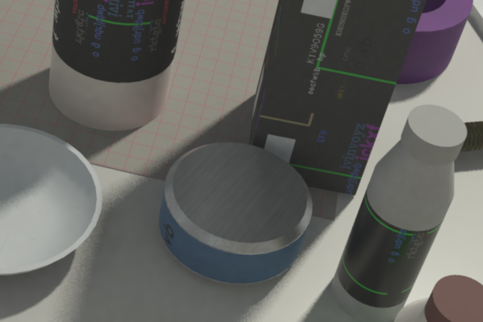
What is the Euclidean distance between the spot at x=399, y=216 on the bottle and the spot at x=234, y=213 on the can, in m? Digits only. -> 0.099
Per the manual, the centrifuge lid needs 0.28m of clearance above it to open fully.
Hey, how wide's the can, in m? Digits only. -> 0.082
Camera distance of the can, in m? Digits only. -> 0.588
